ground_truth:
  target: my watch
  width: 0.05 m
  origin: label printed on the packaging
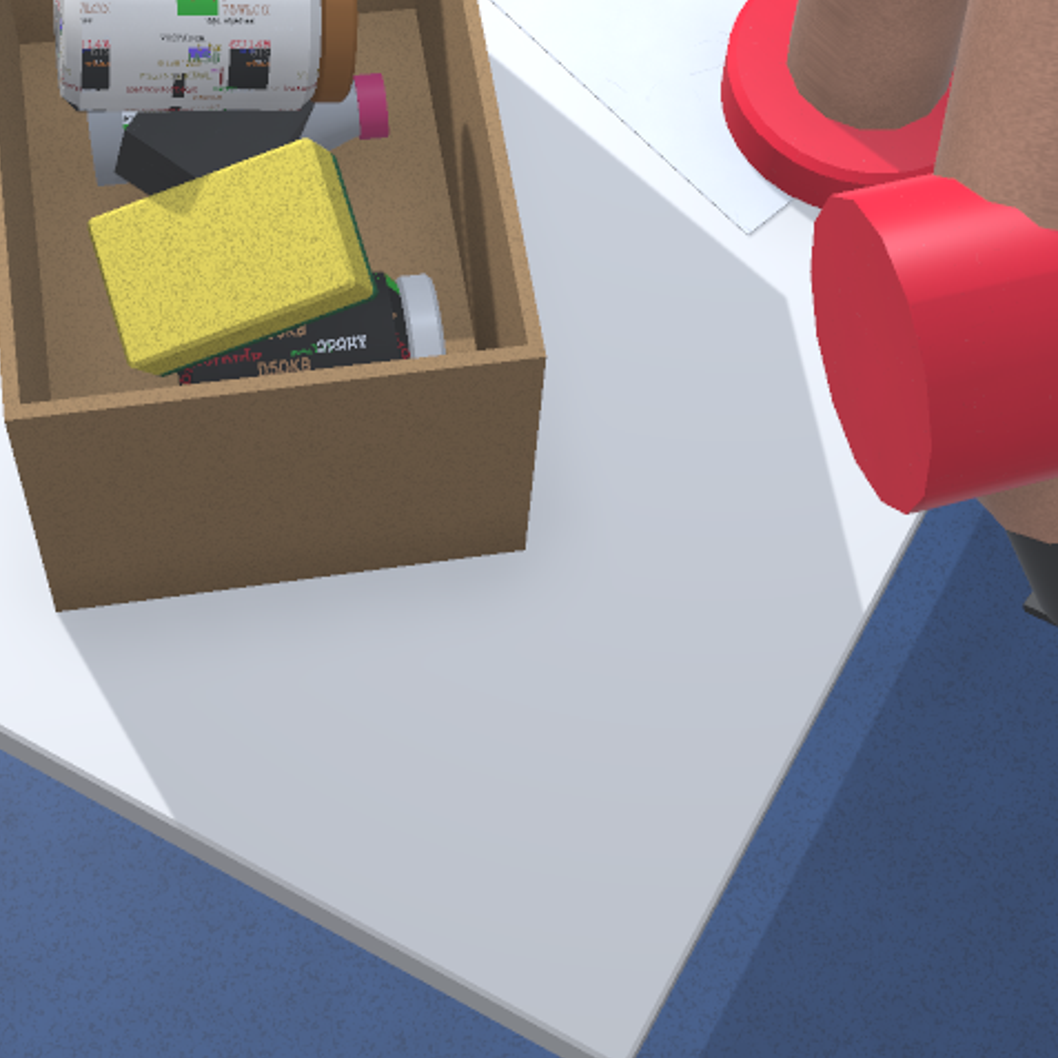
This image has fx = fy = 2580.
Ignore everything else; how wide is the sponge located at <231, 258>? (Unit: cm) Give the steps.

Depth ≈ 103.4 cm
Endpoints: (201, 178), (261, 340)
Span in pixels = sqrt((261 - 201)^2 + (340 - 178)^2) = 173 px
Physical span = depth * span in pixels / focal length = 103.4 * 173 / 2580 = 6.9 cm
